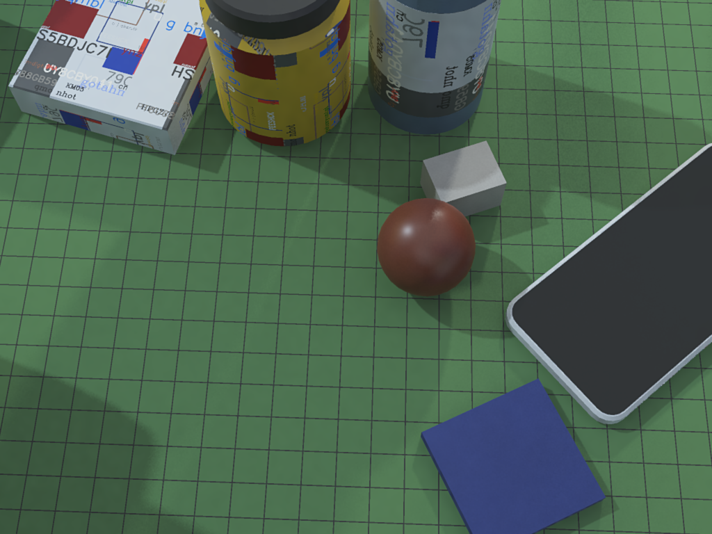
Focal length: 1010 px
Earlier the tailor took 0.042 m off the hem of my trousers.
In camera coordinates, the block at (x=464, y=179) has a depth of 0.458 m.
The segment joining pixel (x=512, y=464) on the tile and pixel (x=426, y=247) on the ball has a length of 0.096 m.
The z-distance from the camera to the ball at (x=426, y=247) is 0.422 m.
